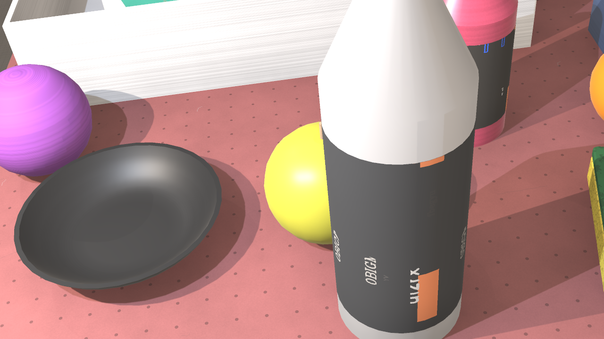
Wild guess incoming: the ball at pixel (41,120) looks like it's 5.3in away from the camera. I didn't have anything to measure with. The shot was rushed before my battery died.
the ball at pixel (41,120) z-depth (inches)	18
